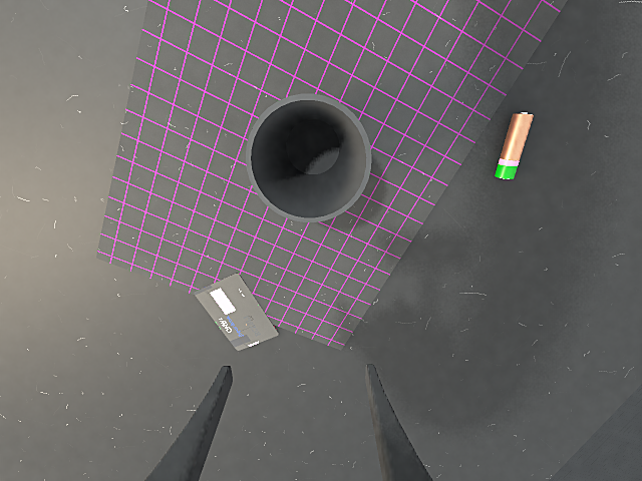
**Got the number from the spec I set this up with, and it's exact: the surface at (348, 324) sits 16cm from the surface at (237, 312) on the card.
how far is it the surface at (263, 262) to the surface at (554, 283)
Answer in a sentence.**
Between the surface at (263, 262) and the surface at (554, 283), the distance is 39.4cm.

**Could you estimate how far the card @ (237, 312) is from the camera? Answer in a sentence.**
Measured from the camera, the card @ (237, 312) is 42.5cm away.

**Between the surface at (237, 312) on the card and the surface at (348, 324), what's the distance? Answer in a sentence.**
The segment joining the surface at (237, 312) on the card and the surface at (348, 324) has a length of 16cm.

